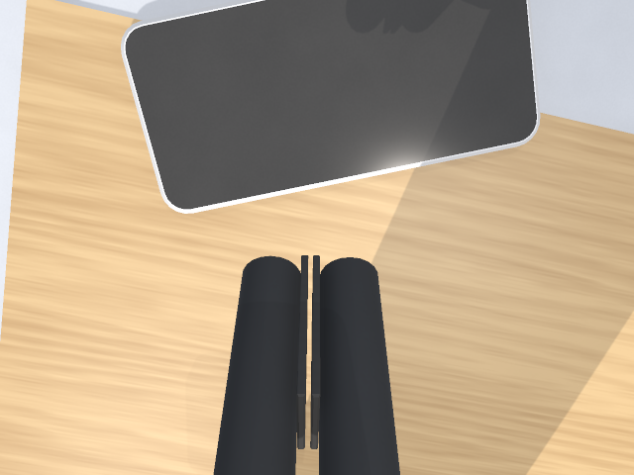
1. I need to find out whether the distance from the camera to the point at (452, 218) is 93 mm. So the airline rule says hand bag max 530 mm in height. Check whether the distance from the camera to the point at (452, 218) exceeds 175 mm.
Yes
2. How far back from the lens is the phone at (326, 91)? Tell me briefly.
Around 195 mm.
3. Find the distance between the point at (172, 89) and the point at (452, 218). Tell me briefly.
Close to 116 mm.
